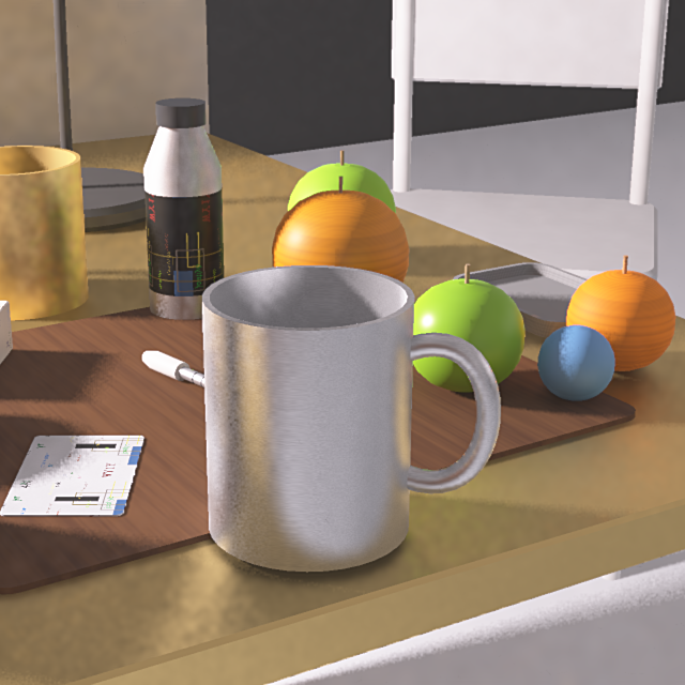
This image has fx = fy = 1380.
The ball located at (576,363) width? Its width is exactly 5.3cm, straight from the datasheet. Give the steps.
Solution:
True size ≈ 5.3 cm, as given
No estimate is needed, so the answer is 5.3 cm.
